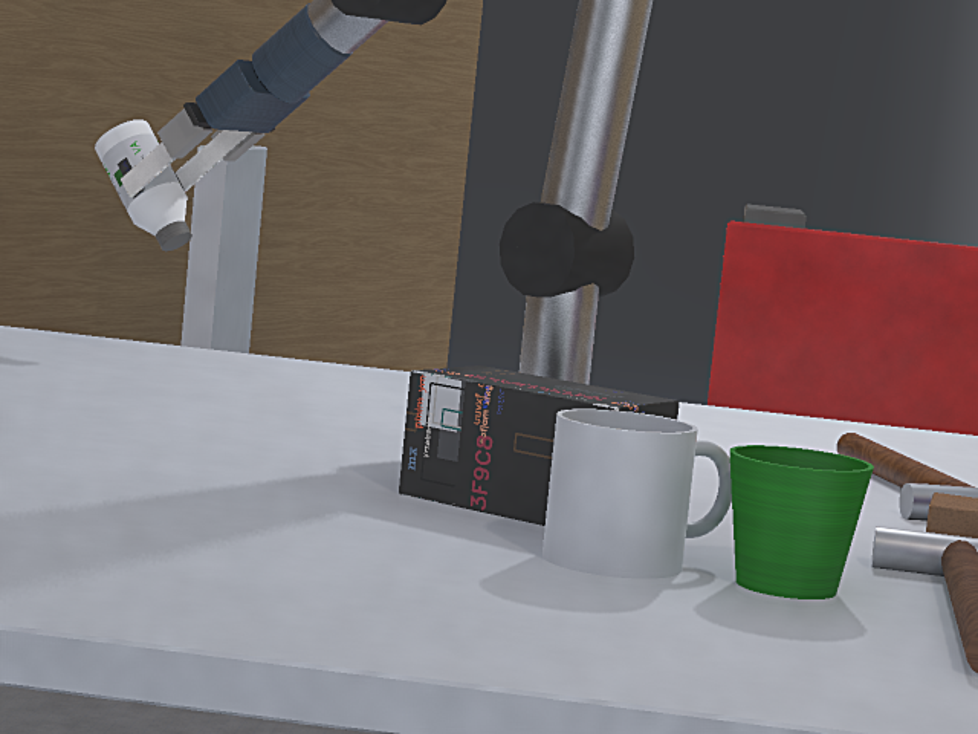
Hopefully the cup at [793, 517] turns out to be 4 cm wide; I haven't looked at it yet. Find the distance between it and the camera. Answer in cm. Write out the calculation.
True size ≈ 7.3 cm
Opposite edges: (732, 515), (855, 530)
Apparent size = √((855 − 732)² + (530 − 515)²) = 124 px
Focal length ≈ 2260 px
Depth = focal length × true size / apparent size = 2260 × 7.3 / 124 = 133.0 cm
